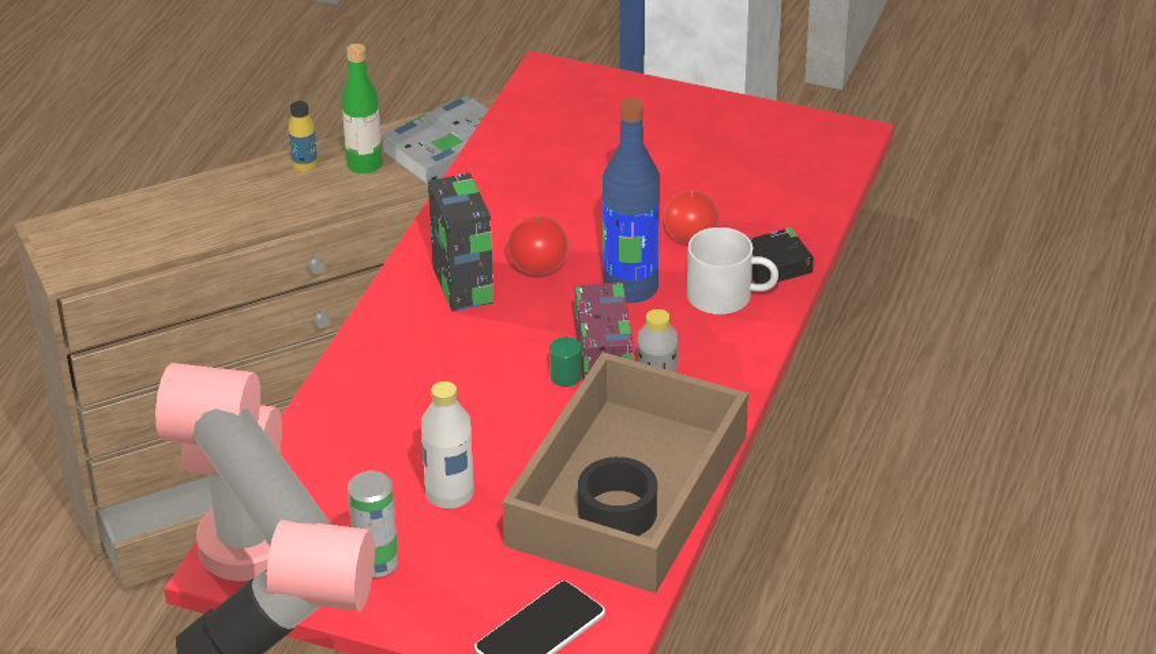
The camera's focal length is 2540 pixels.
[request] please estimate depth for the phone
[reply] 2.98m
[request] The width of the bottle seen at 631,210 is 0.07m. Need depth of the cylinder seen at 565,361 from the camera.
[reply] 3.12m
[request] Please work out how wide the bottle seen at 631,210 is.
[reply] 0.07m
